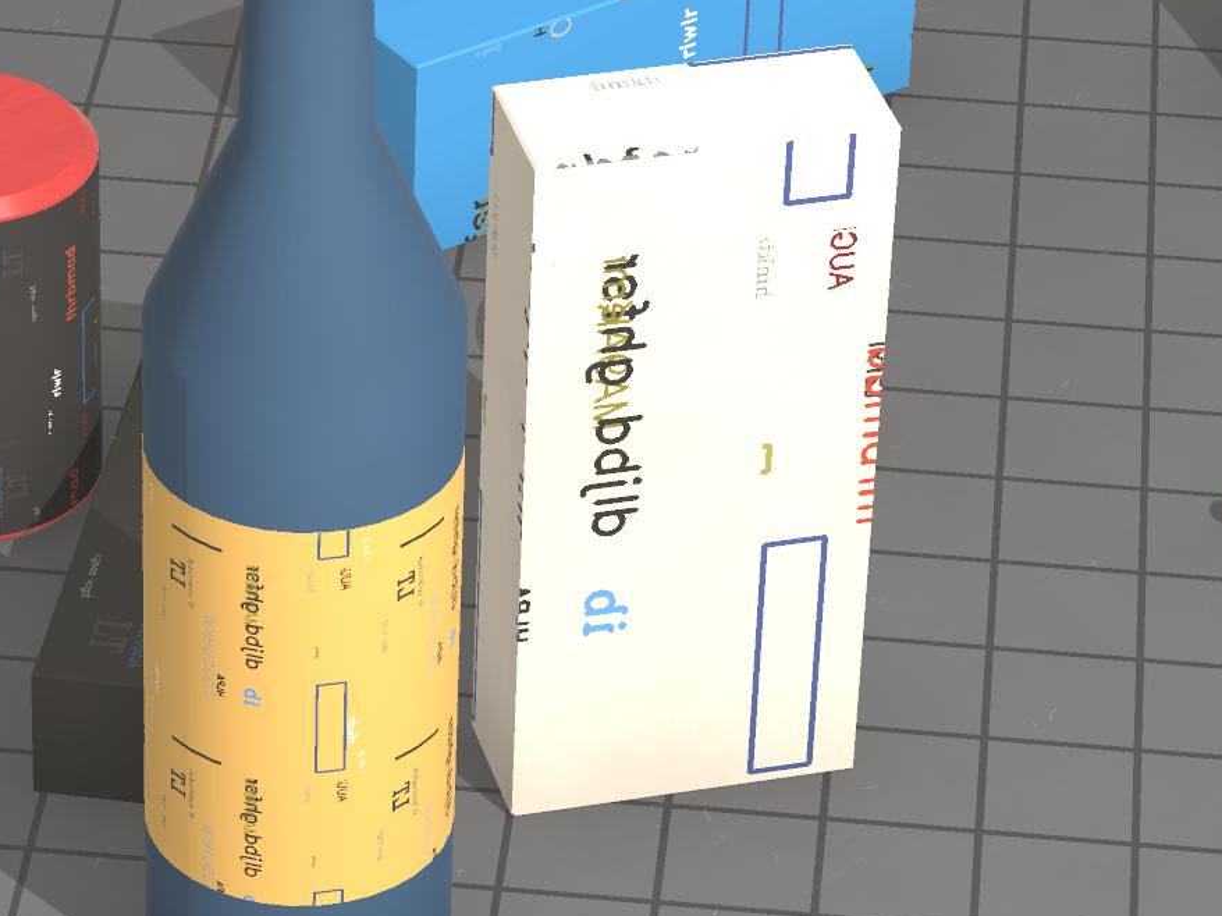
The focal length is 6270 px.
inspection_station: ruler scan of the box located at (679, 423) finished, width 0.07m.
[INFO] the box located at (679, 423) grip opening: 0.07m
